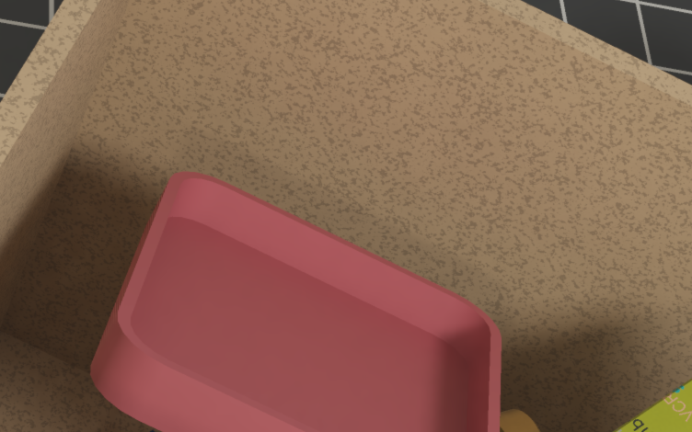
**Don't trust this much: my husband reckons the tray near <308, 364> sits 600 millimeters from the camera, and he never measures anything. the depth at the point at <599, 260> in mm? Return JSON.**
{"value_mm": 643}

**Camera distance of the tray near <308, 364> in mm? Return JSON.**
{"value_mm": 576}

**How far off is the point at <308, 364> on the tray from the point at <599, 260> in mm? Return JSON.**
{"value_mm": 107}

